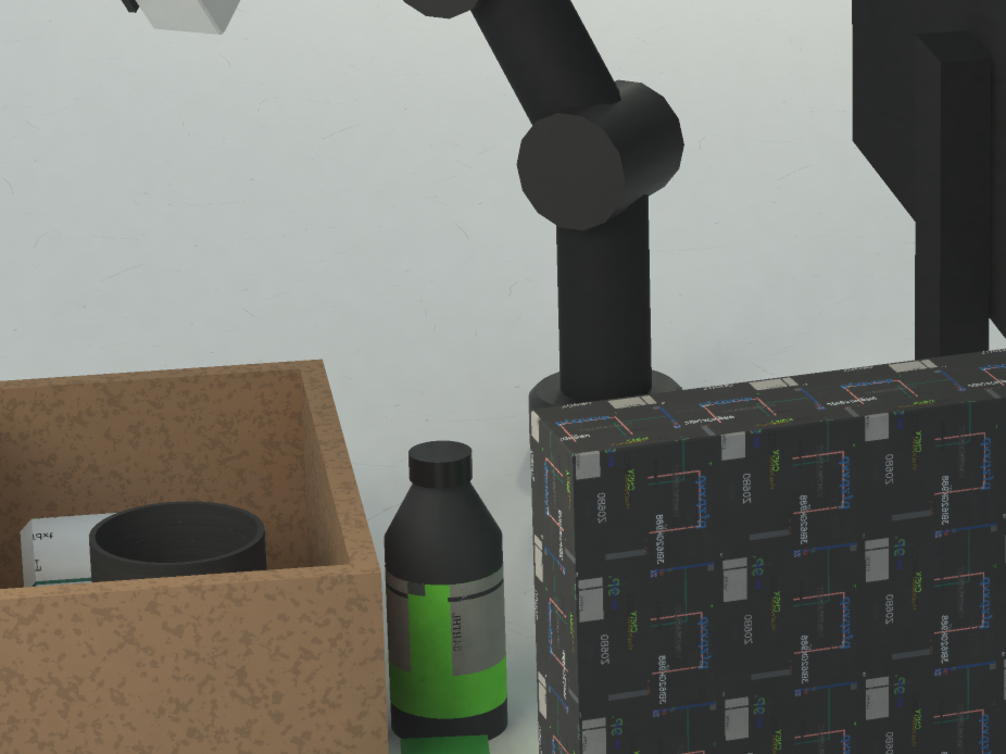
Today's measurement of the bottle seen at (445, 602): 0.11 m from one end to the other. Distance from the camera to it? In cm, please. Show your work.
Physical size = 11.0 cm (from the question)
Endpoints: (440, 441), (449, 736)
Size in the image = sqrt((449 - 440)^2 + (736 - 441)^2) = 295 px
Focal length: about 4560 px
Depth = focal length * physical size / size in the image = 4560 * 11.0 / 295 = 170.0 cm
